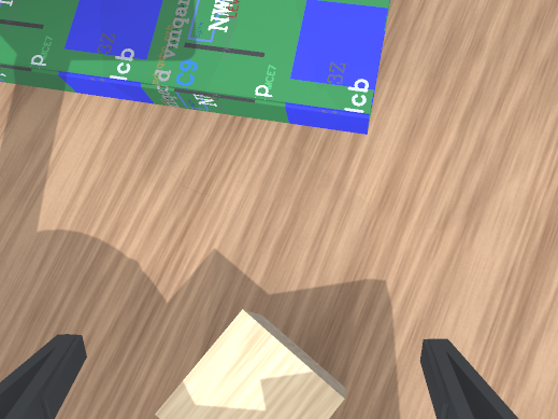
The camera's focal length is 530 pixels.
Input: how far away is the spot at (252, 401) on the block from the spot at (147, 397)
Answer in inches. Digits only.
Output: 1.8
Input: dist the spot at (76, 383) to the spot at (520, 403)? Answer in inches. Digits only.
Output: 4.7
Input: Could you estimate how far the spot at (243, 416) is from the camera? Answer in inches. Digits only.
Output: 4.5
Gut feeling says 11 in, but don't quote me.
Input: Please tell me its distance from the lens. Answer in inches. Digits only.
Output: 4.5
